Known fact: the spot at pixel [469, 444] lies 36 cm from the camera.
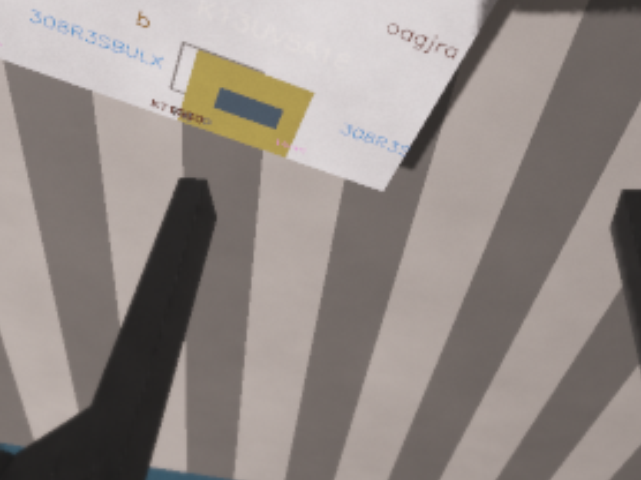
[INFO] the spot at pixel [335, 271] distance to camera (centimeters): 27.3
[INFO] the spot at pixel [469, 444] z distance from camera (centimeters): 36
